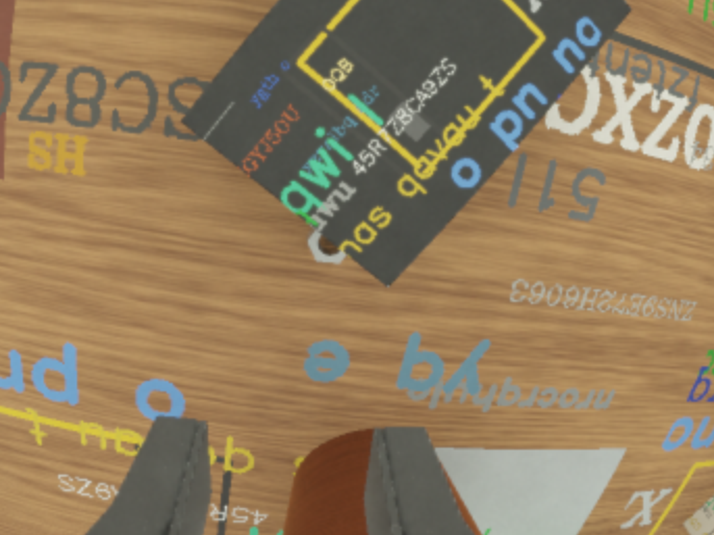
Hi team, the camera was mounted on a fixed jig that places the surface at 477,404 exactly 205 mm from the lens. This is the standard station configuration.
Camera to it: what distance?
That's given as 205 mm.
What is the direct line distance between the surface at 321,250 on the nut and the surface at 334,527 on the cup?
I get 86 mm.
